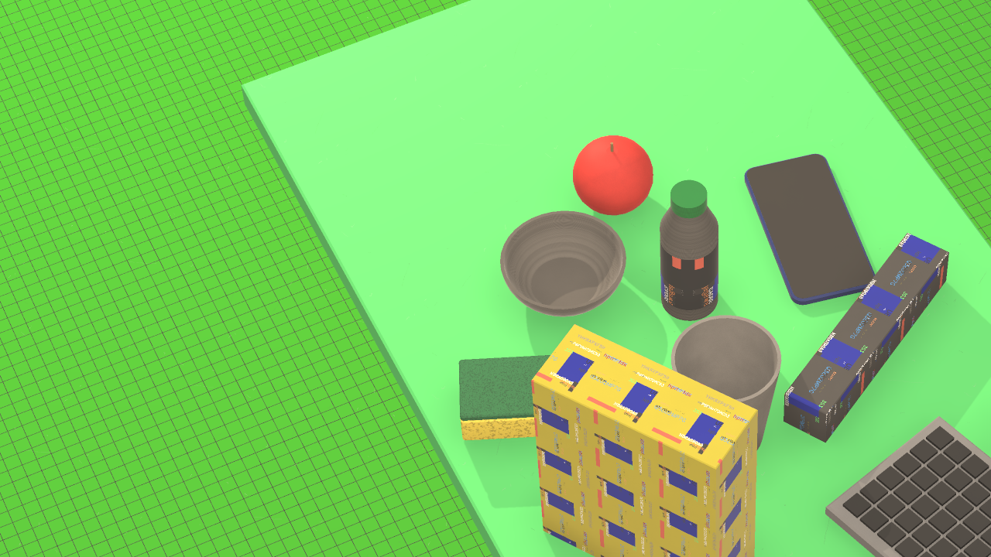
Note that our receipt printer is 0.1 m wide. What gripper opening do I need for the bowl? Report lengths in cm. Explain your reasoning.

Distance ≈ 246.7 cm
Endpoints: (500, 263), (625, 263)
Apparent size = 625 − 500 = 125 px
Focal length ≈ 2900 px
Physical size = distance × apparent size / focal length = 246.7 × 125 / 2900 = 10.6 cm
